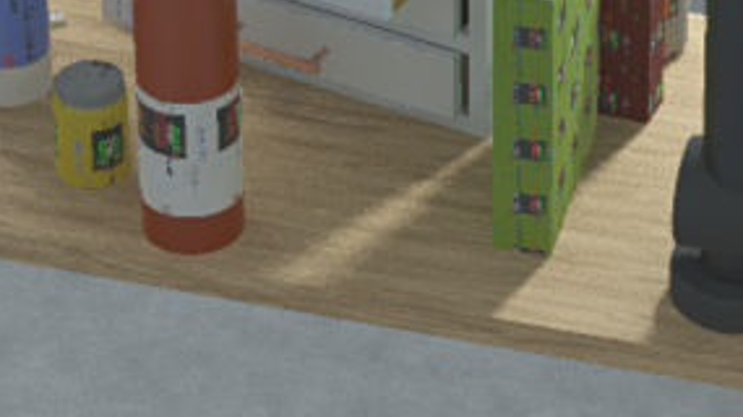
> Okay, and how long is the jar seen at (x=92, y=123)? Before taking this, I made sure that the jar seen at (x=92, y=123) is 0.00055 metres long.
That 0.00055 metres doesn't fit this picture. I'd estimate 0.11 metres.
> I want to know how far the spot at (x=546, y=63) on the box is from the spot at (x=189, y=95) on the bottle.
0.3 metres
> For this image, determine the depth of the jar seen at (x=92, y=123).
4.09 metres
